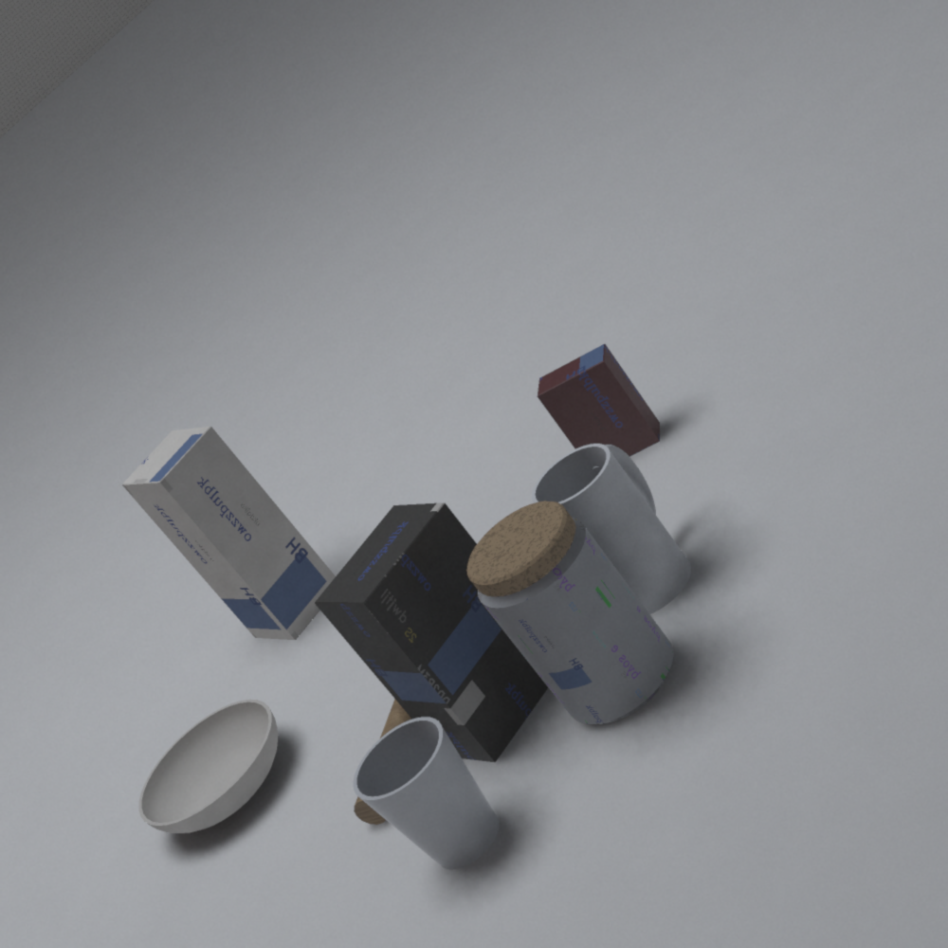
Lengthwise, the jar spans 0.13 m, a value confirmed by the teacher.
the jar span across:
0.07 m
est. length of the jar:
0.13 m
